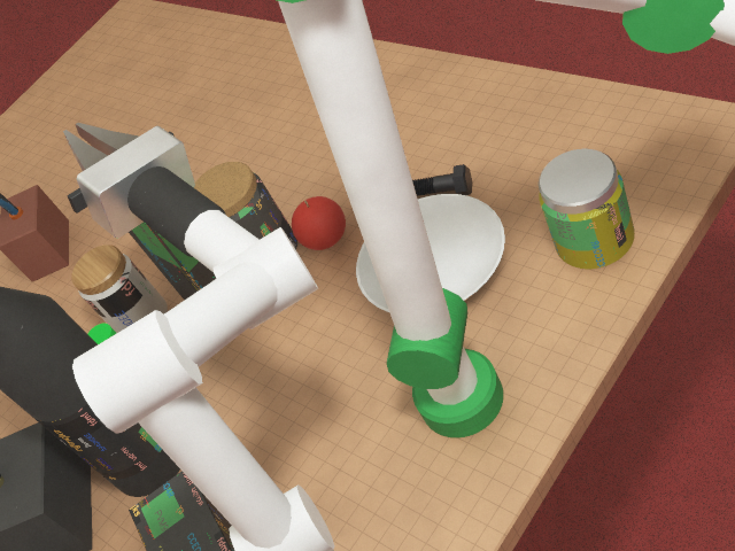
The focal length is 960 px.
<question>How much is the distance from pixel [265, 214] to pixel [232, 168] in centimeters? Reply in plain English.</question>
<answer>That's roughly 6.4 centimetres.</answer>
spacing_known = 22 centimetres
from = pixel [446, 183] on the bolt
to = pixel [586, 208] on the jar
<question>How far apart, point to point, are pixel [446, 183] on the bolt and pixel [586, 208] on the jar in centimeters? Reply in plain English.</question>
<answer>According to the information above, 22 centimetres.</answer>
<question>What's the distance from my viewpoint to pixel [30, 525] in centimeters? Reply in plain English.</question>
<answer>89.9 centimetres from the camera.</answer>
